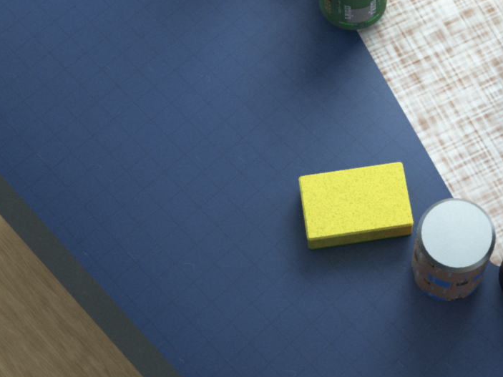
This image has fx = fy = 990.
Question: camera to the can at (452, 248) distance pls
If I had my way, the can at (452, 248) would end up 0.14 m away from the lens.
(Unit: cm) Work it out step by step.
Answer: Real span ≈ 7.0 cm
Opposite edges: (416, 237), (488, 261)
Span in the image = √((488 - 416)² + (261 - 237)²) = 76 px
Depth = focal length × real span / span in the image = 990 × 7.0 / 76 = 91.2 cm
